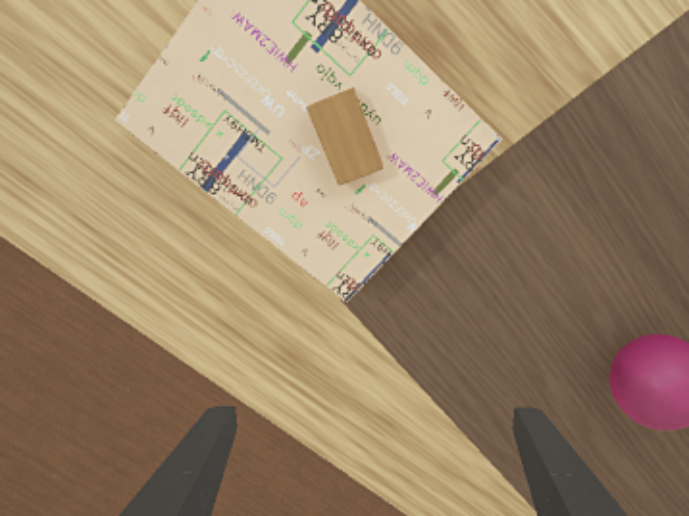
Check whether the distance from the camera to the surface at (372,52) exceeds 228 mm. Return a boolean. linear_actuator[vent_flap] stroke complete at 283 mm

True

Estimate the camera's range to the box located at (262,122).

About 323 mm.

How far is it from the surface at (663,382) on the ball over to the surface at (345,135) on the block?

About 258 mm.

